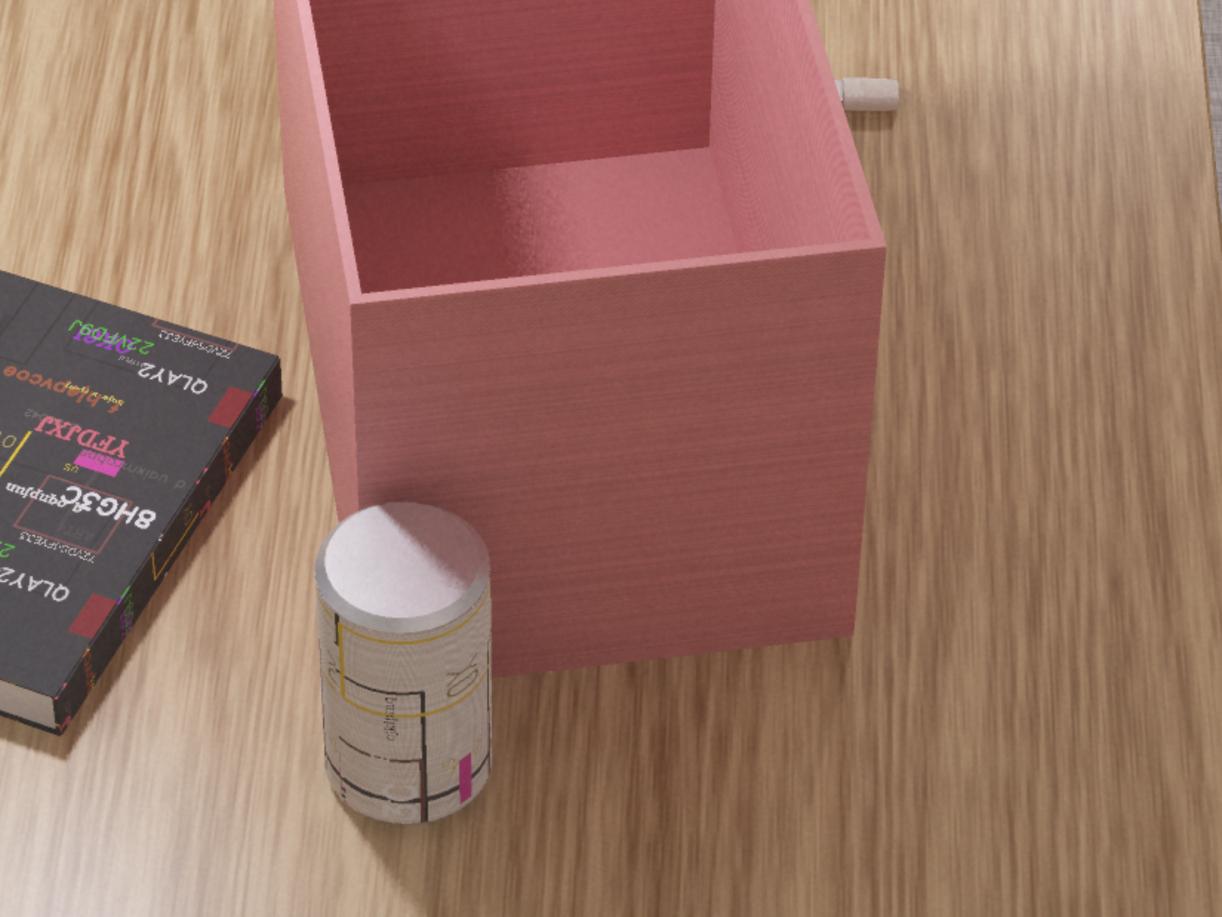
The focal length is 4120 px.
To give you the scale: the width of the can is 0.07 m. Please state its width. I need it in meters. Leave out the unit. 0.07
